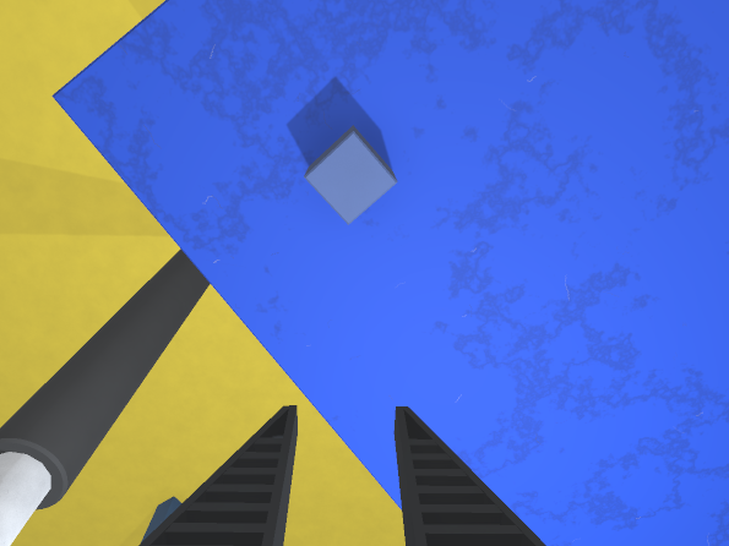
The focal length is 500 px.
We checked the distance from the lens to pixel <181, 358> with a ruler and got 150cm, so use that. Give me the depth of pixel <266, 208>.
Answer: 40.7cm
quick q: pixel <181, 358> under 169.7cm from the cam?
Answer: Yes
